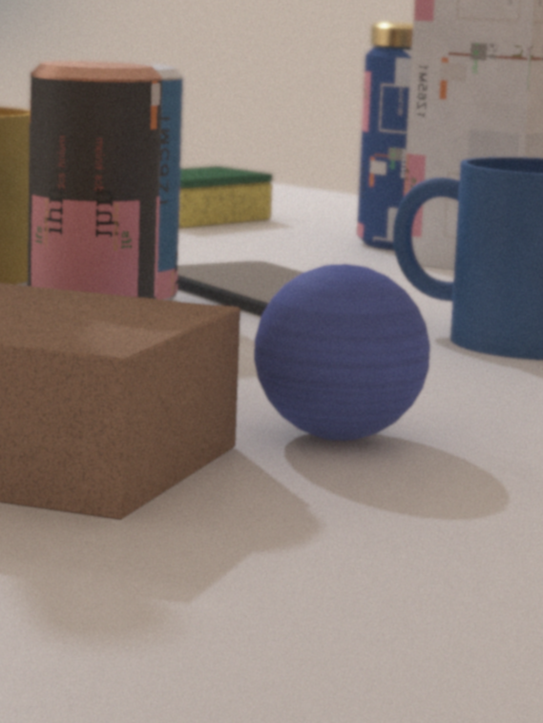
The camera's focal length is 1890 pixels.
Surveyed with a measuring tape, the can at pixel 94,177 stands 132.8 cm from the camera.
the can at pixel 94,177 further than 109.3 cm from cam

yes

